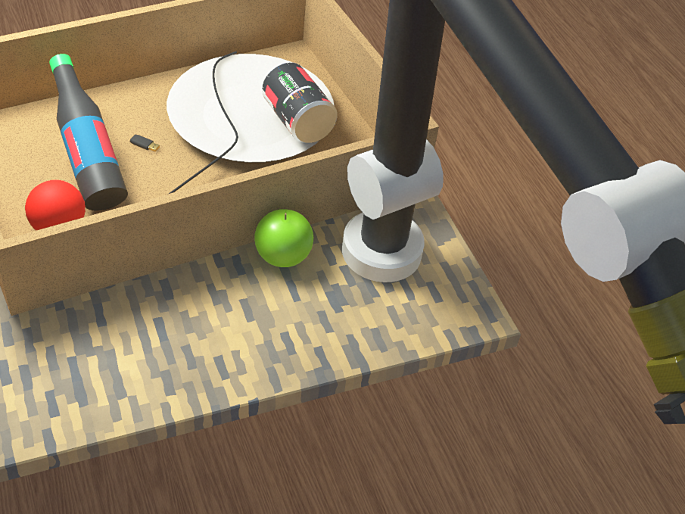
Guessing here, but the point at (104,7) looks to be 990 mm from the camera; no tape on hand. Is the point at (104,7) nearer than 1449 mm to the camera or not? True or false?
false
